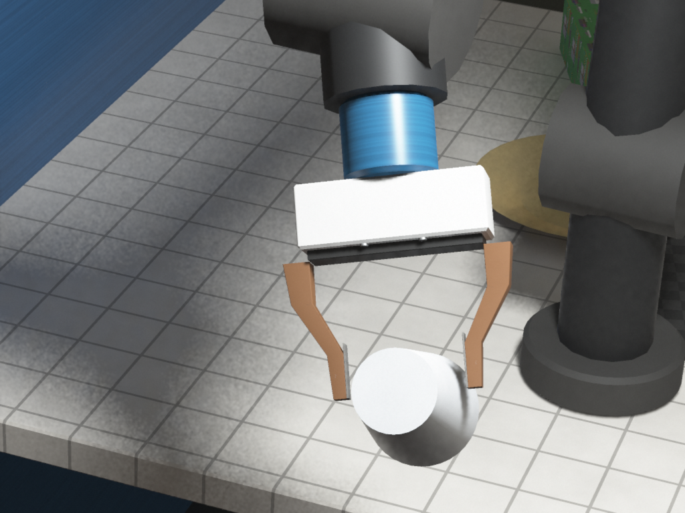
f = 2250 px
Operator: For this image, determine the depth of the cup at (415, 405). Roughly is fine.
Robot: 1.2m
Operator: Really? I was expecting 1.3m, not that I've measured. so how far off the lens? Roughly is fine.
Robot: 1.2m
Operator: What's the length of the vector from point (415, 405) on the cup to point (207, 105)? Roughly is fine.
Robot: 1m
